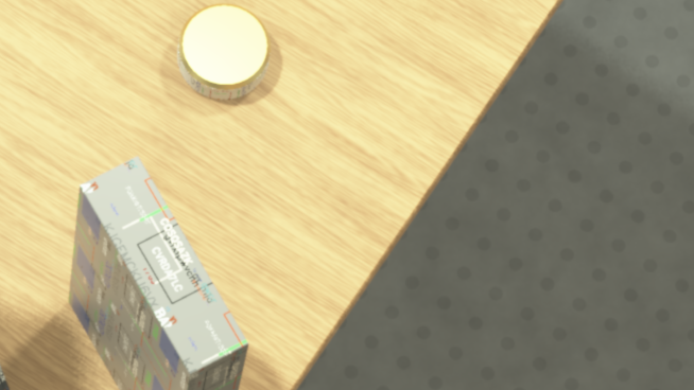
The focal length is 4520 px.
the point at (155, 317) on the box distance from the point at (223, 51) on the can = 1.5 ft
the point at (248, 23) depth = 13.6 ft
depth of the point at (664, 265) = 16.8 ft
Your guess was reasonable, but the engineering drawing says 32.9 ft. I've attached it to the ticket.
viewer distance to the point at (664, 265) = 32.9 ft
